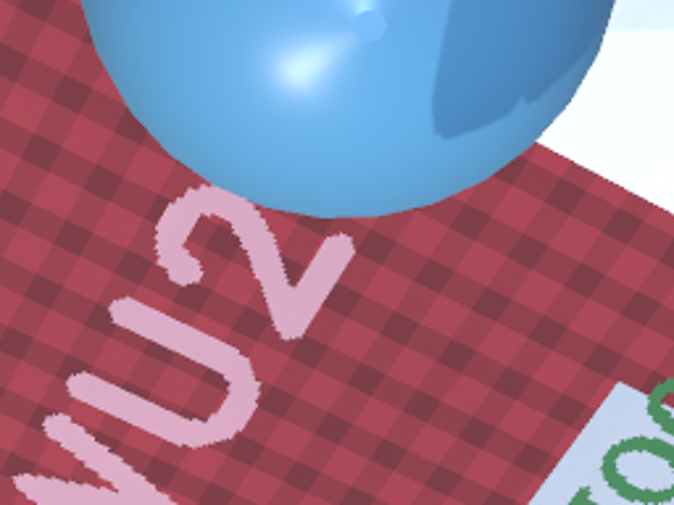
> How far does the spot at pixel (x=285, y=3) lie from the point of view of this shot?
0.144 m
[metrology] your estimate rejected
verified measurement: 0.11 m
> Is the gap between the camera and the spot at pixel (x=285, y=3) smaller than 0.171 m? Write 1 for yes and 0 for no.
1
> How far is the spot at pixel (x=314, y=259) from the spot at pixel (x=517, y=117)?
0.058 m
